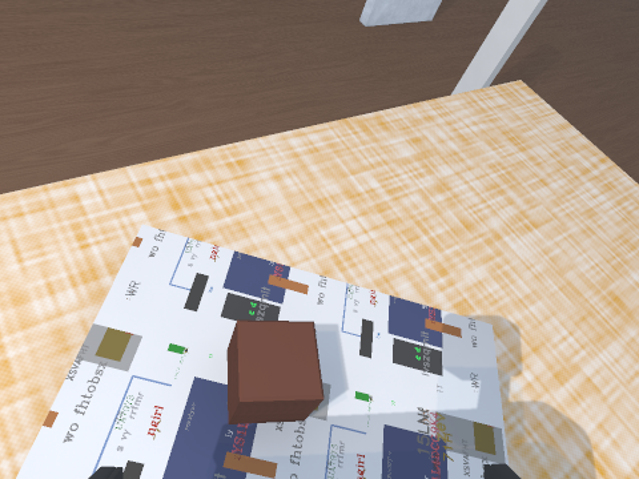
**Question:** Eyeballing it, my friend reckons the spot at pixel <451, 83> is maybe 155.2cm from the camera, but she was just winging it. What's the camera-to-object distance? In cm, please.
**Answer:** I'd estimate 196.1cm.

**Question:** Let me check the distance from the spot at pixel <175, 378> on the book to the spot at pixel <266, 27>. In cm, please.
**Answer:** About 184.5cm.

